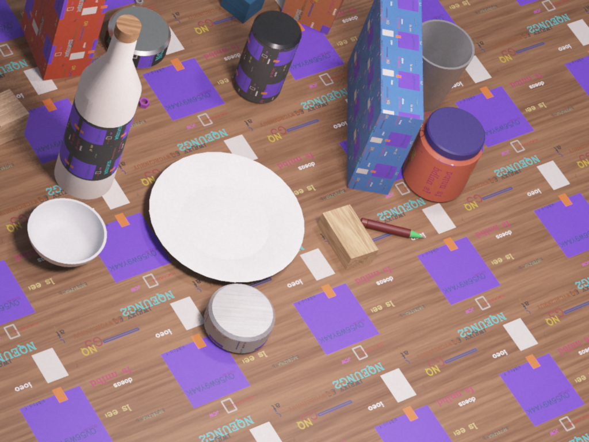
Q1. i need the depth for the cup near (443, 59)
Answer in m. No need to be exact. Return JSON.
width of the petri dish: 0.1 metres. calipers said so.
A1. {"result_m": 3.2}

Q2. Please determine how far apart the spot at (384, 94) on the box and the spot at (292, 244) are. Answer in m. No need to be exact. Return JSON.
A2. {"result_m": 0.2}

